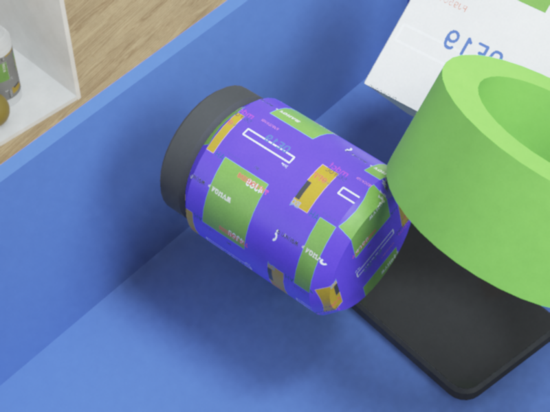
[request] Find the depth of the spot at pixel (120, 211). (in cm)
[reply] approx. 63.1 centimetres
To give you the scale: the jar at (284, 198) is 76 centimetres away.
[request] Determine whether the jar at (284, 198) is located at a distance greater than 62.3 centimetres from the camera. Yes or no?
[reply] yes
